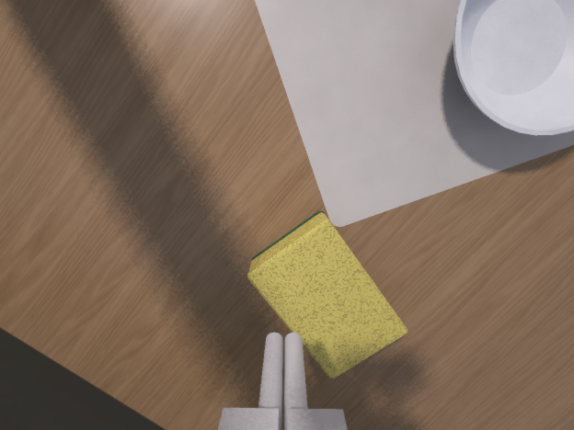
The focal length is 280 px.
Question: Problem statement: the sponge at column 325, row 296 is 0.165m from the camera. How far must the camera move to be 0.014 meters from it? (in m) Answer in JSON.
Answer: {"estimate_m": 0.151}

